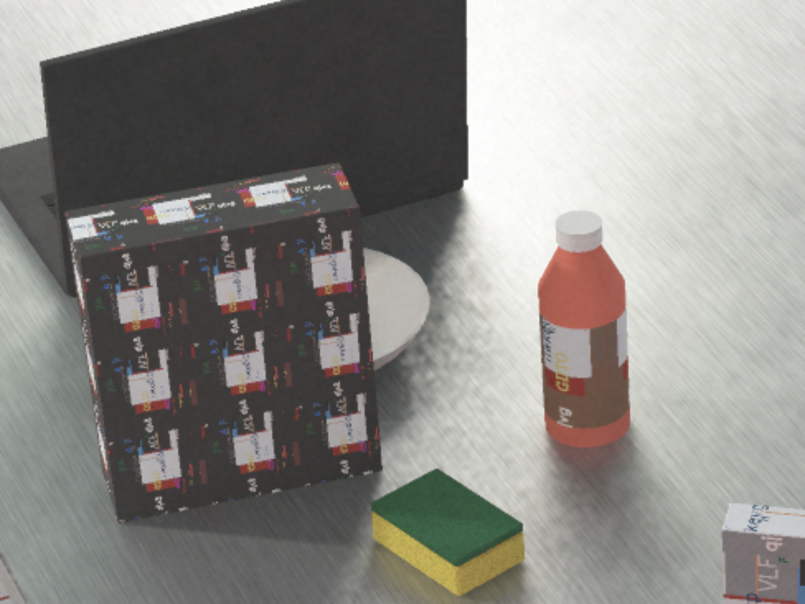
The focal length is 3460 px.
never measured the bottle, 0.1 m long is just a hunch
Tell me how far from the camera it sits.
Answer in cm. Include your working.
Actual span ≈ 16.1 cm
Edges: (578, 210), (587, 446)
Apparent span = √((587 − 578)² + (446 − 210)²) = 236 px
Depth = focal length × actual span / apparent span = 3460 × 16.1 / 236 = 236.0 cm
